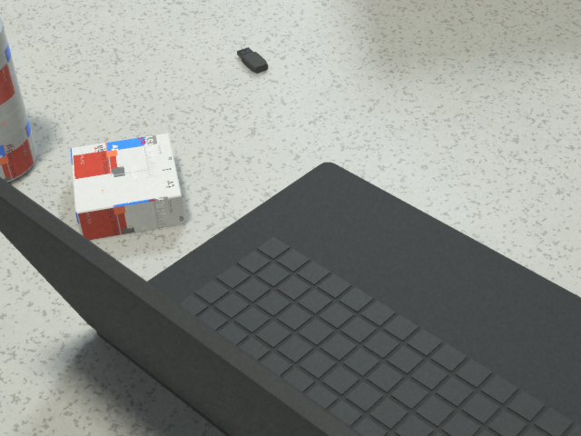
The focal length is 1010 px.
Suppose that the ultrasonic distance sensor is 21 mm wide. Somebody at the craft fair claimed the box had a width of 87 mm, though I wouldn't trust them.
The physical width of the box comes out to 72 mm.
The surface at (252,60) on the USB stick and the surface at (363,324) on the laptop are 336 mm apart.
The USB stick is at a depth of 890 mm.
